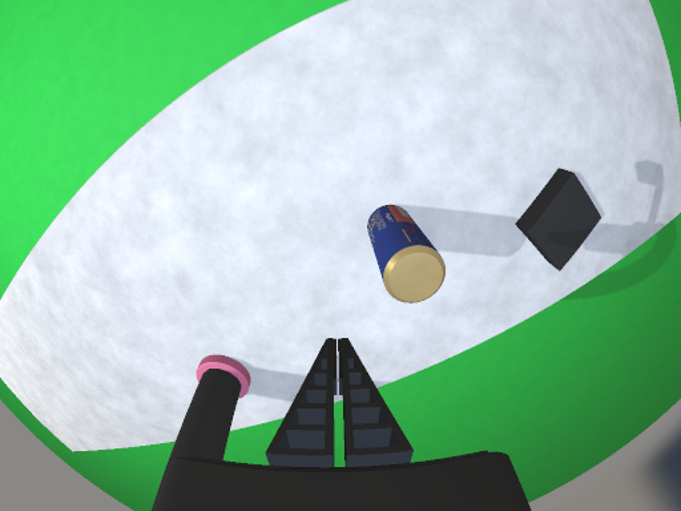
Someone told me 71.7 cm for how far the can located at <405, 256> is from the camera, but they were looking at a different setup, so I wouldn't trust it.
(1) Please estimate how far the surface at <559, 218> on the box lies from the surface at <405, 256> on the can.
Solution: 25.4 cm
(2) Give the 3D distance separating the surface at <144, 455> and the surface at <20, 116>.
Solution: 245.7 cm
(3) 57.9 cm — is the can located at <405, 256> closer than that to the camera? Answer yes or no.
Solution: yes
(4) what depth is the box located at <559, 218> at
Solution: 33.2 cm
